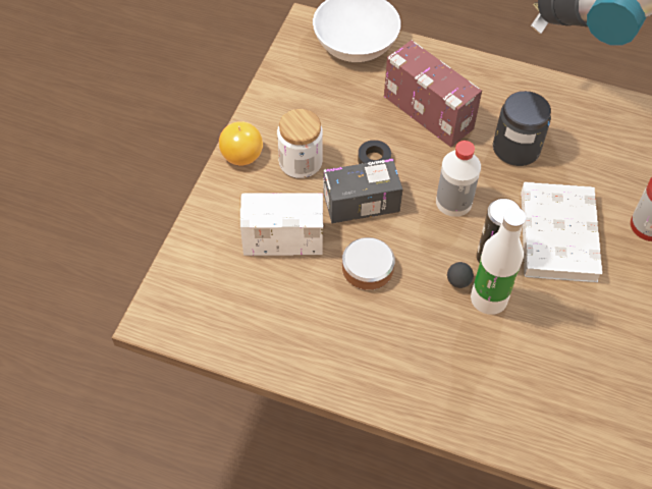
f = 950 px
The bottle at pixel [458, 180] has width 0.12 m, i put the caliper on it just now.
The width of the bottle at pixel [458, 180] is 0.12 m.
